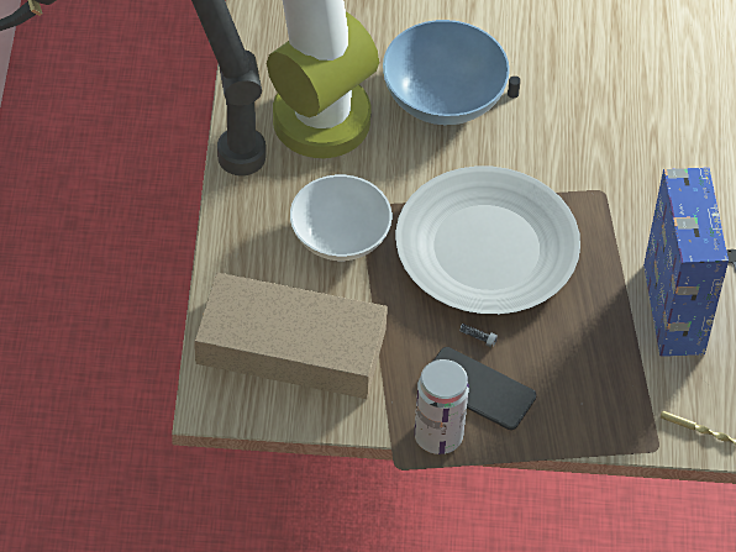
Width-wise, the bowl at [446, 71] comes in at 0.18 meters.
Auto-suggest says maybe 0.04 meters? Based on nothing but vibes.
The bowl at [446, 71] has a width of 0.18 meters.
